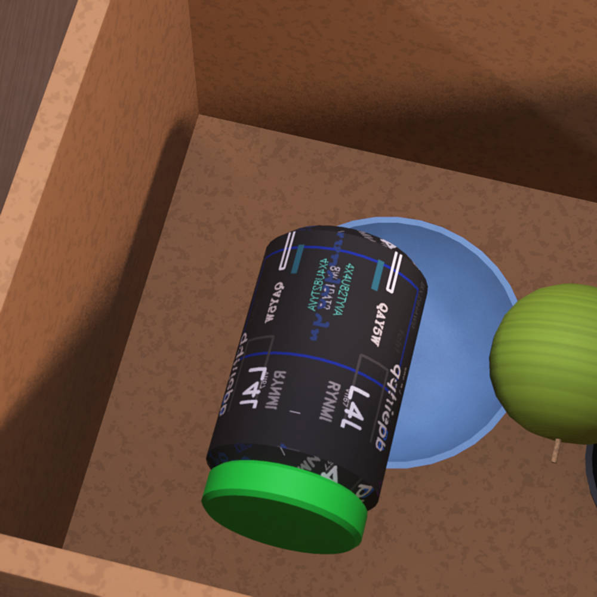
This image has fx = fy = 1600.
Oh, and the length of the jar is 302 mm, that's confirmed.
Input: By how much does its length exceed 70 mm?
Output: 232 mm
